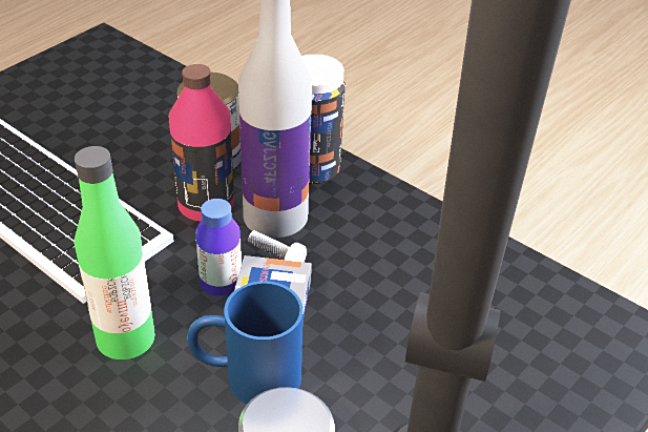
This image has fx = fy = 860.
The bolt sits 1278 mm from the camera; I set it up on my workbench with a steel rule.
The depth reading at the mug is 1031 mm.
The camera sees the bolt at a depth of 1278 mm.
